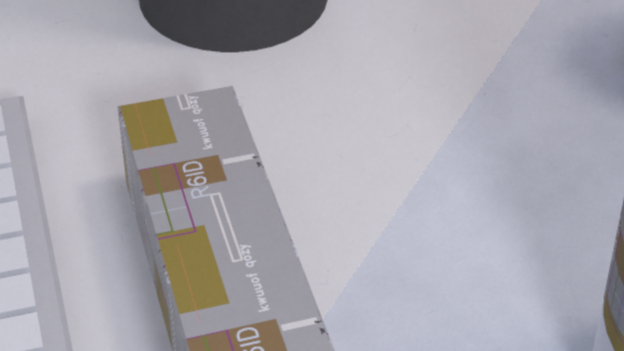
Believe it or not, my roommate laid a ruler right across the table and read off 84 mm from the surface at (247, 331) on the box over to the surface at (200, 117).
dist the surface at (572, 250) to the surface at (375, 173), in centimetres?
I get 6.8 cm.
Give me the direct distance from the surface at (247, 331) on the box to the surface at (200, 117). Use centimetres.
It's 8.4 cm, as stated.
